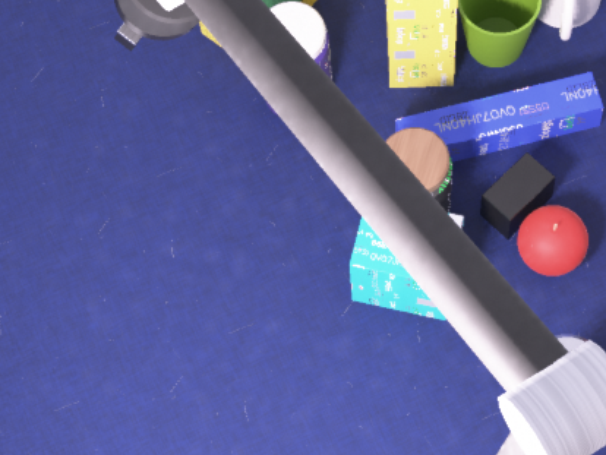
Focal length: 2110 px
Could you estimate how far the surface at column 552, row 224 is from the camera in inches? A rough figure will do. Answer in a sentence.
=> The surface at column 552, row 224 has a depth from the camera of 75 in.
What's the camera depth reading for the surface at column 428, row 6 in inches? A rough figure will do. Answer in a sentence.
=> The surface at column 428, row 6 sits 73 in from the camera.
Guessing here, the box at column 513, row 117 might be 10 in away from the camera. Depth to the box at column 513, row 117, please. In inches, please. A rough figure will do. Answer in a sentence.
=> The depth at the box at column 513, row 117 is 77 in.
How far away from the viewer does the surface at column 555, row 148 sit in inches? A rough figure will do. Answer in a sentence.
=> The surface at column 555, row 148 sits 78 in from the camera.
